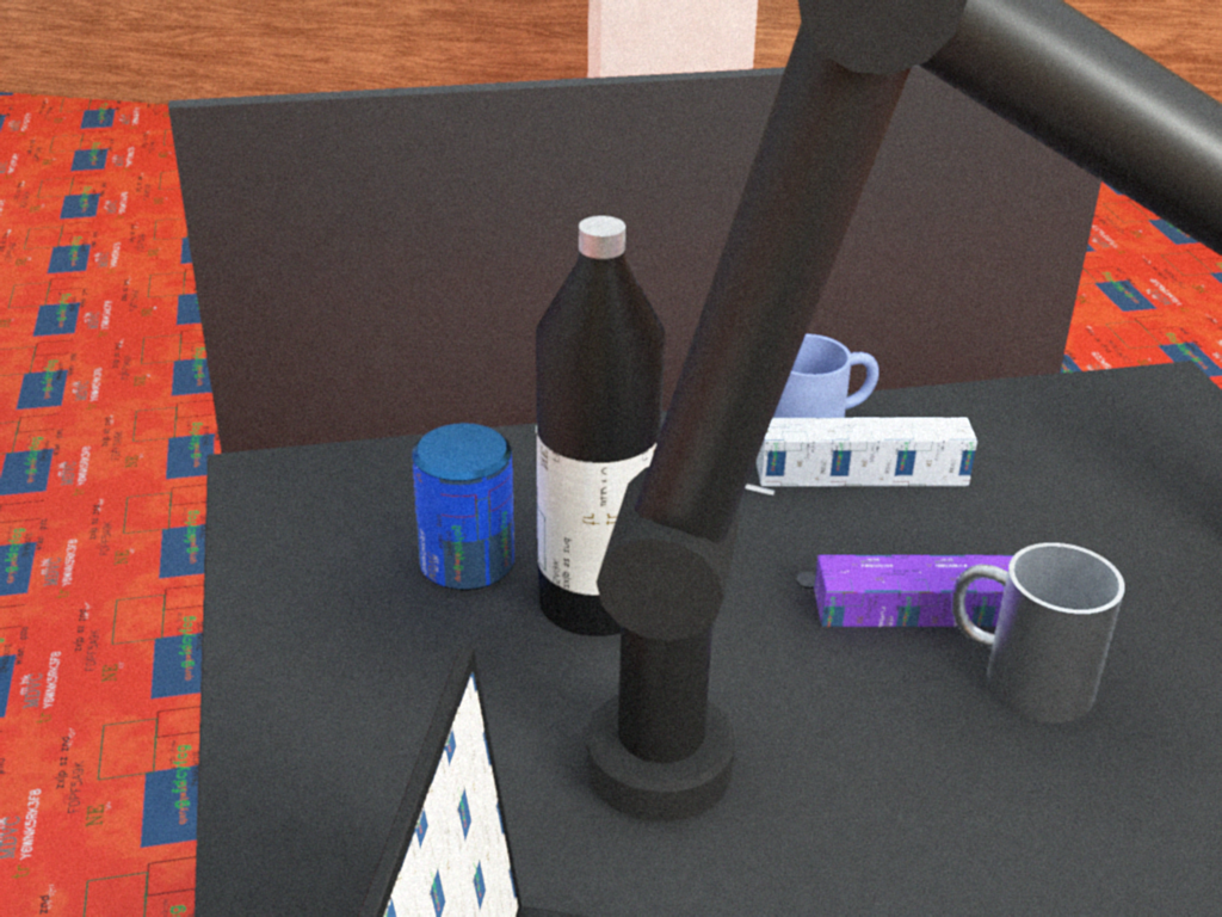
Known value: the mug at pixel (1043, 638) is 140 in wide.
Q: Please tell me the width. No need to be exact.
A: 140 in can't be right. It looks like about 4 in.
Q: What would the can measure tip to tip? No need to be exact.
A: 5 in
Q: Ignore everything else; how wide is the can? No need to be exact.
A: 3 in
